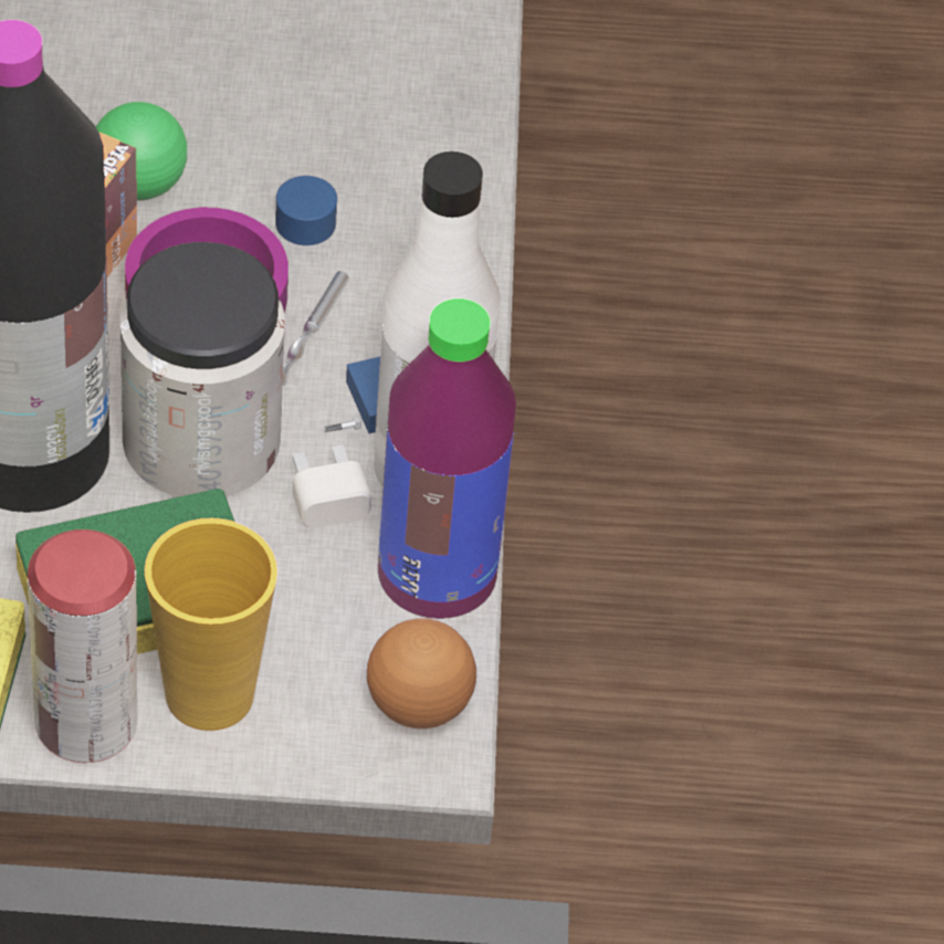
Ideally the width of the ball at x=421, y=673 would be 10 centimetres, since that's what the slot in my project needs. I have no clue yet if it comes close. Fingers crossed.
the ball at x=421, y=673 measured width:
6 centimetres
